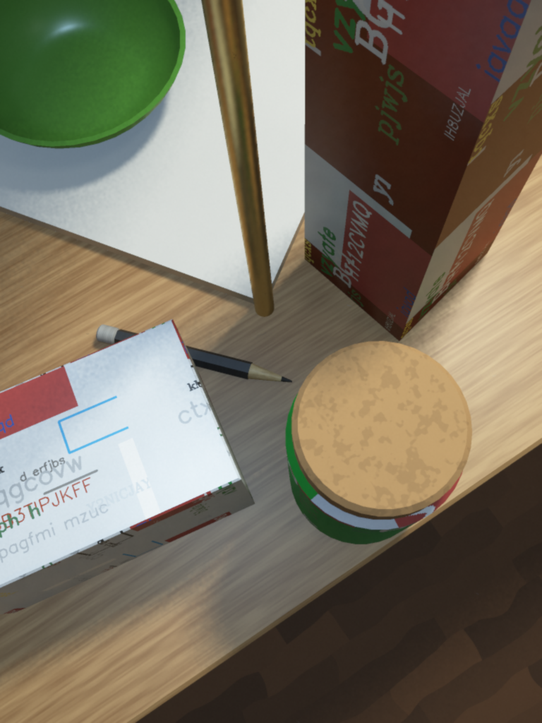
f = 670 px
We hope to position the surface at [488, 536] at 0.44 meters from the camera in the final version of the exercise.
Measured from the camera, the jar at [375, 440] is 0.21 meters away.
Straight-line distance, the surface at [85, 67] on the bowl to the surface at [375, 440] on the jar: 0.29 meters.
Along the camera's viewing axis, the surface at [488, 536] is 0.96 meters out.
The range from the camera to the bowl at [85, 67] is 0.39 meters.
